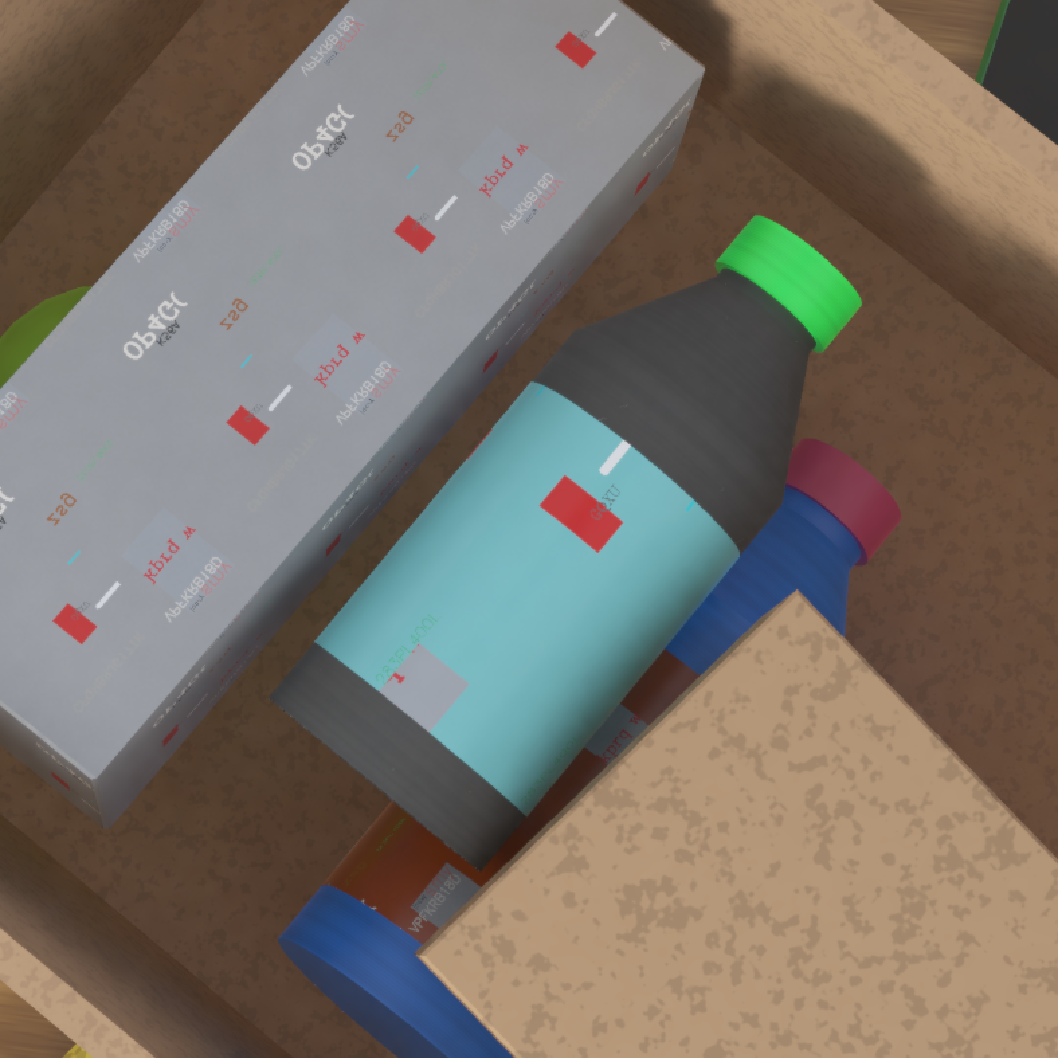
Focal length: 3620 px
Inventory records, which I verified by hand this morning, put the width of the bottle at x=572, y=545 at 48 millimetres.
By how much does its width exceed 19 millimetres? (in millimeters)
That would be 29 millimetres.
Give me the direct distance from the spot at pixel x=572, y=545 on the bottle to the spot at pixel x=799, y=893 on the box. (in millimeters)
I get 73 millimetres.
